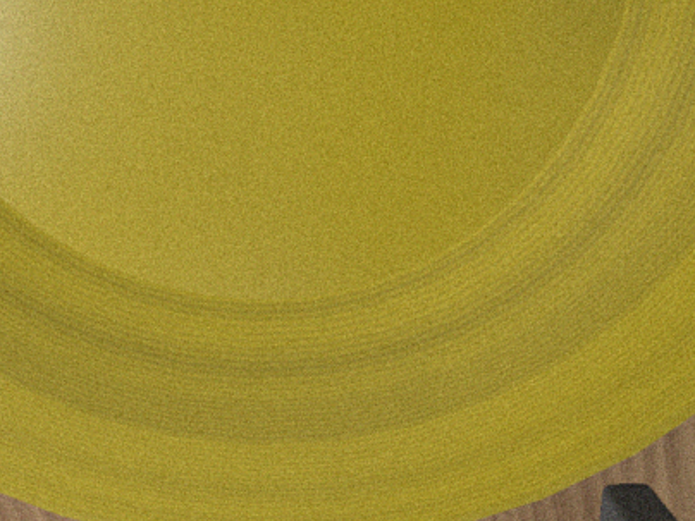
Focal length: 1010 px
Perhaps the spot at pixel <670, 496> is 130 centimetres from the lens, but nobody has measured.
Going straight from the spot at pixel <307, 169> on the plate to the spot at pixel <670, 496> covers 12 centimetres.
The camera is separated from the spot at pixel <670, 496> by 25 centimetres.
